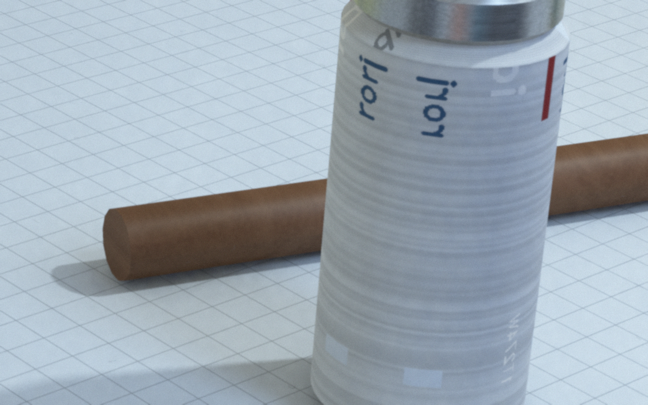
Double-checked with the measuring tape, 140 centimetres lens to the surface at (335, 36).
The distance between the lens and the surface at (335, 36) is 140 centimetres.
